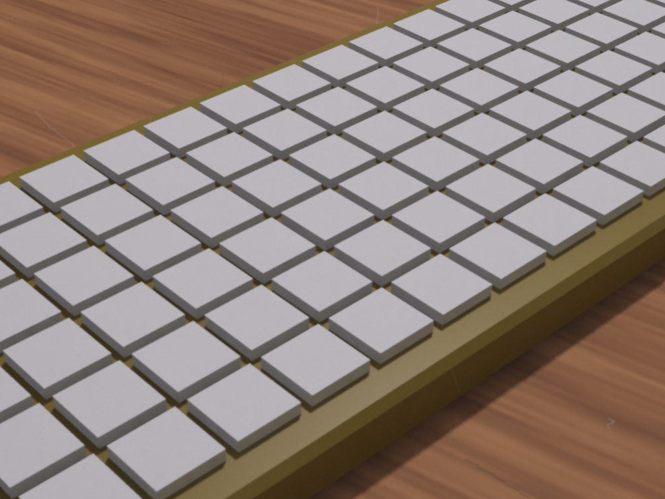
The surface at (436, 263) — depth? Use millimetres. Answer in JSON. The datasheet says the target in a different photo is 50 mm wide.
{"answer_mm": 284}
